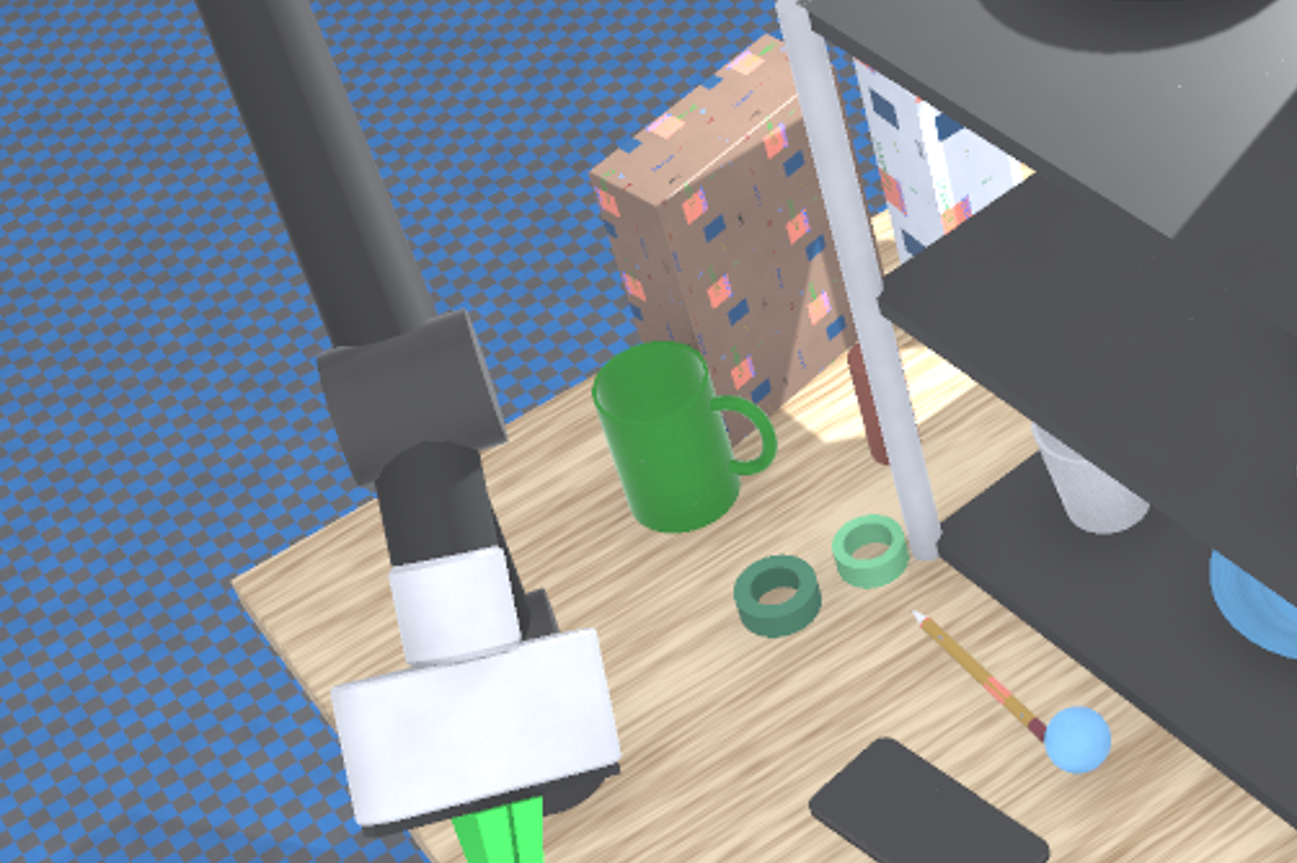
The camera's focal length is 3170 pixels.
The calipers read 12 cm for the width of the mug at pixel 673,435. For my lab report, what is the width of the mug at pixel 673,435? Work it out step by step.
True size = 12.0 cm (your figure)
No estimate is needed, so the answer is 12.0 cm.
